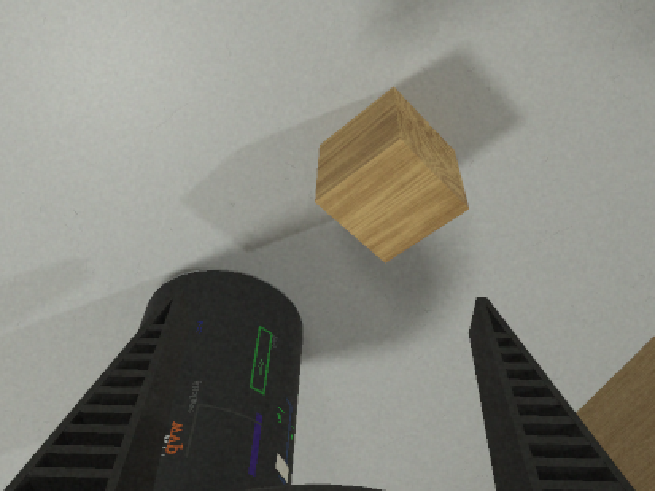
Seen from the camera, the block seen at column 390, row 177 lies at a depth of 0.201 m.
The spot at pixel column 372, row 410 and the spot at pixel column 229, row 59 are 0.209 m apart.
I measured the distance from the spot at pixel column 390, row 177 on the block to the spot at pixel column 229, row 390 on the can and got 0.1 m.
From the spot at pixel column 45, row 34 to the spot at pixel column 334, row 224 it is 0.133 m.
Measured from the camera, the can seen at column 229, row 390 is 0.236 m away.
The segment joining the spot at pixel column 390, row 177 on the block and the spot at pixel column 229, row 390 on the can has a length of 0.1 m.
